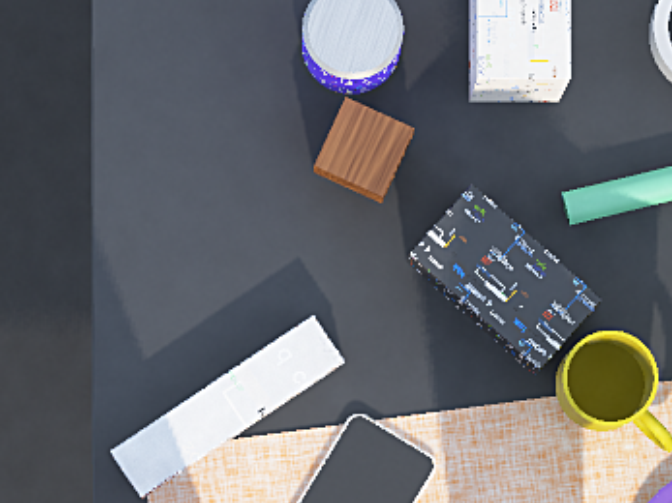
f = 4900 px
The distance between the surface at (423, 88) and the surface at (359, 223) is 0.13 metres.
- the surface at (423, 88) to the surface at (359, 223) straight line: 0.13 metres
